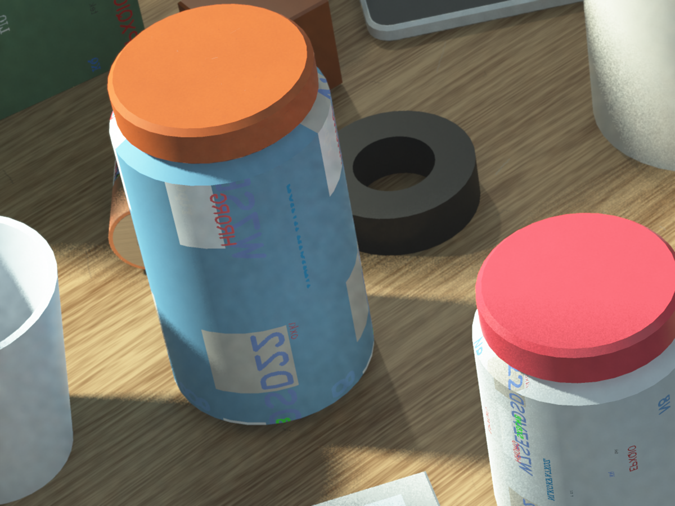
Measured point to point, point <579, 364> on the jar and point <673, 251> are 0.053m apart.
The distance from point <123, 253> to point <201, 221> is 0.14m.
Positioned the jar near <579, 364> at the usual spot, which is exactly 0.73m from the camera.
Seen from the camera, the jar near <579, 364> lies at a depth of 0.73m.
